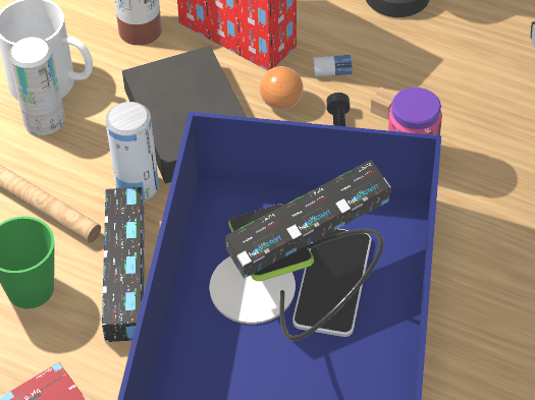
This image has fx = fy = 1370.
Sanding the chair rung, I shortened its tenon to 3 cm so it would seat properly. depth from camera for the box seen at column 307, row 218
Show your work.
Physical size ~ 19.7 cm
Edge pixels: (232, 258), (384, 178)
Apparent size = sqrt((384 - 232)**2 + (258 - 178)**2) = 172 px
Depth = focal length * physical size / apparent size = 1370 * 19.7 / 172 = 156.9 cm
